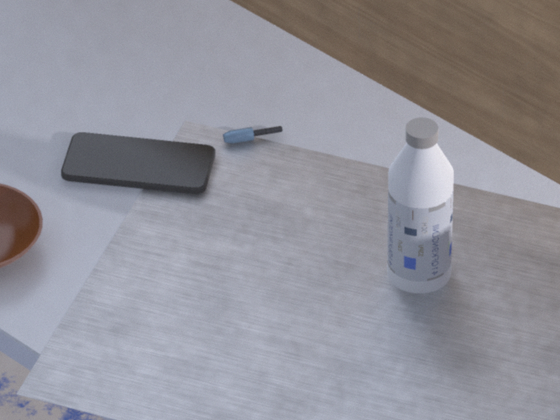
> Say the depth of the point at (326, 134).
about 3.67 m
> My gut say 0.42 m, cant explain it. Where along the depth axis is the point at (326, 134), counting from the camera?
about 3.67 m
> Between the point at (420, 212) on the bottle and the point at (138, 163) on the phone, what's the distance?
about 0.34 m
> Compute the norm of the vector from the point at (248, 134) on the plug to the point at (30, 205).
about 0.24 m
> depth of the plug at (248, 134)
about 3.66 m
